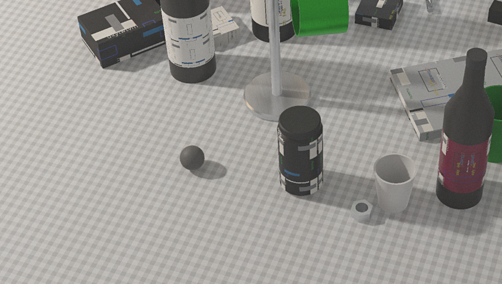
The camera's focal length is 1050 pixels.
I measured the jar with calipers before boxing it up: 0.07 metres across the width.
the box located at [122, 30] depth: 1.95 metres
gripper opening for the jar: 0.07 metres
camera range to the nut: 1.69 metres
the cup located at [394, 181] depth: 1.7 metres
